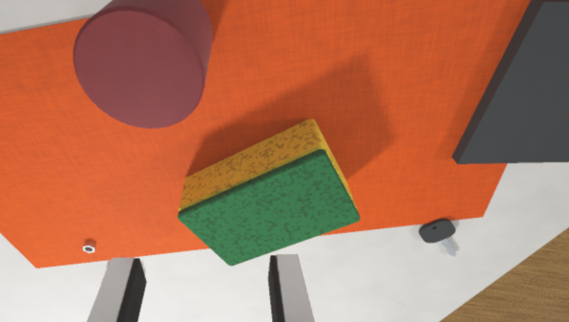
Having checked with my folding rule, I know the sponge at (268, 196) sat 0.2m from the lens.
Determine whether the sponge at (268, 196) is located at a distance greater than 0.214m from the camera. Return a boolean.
False
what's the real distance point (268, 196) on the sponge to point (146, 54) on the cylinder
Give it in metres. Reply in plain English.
A straight line from point (268, 196) on the sponge to point (146, 54) on the cylinder would be 0.111m long.
